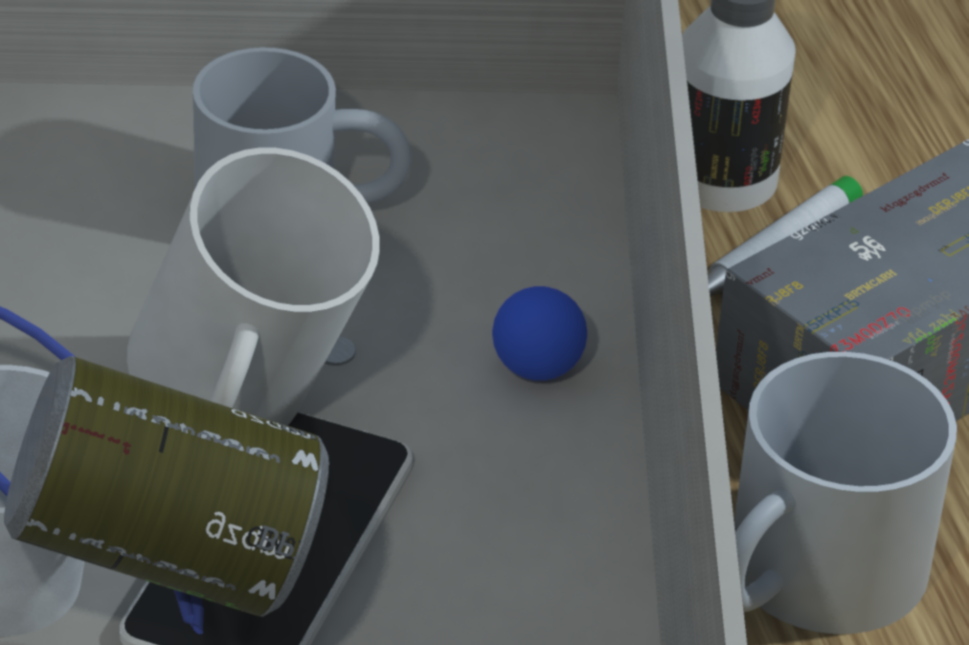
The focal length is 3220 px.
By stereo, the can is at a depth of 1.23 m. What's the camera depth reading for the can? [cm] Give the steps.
Depth ≈ 123.0 cm (your figure)
Answer: 123.0 cm
